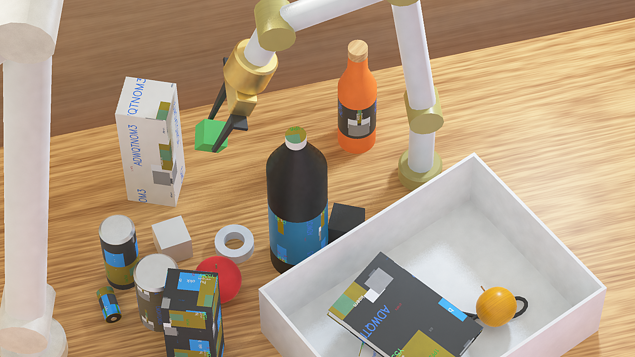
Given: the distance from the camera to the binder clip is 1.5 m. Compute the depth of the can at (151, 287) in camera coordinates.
2.9 m
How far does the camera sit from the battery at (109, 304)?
3 m
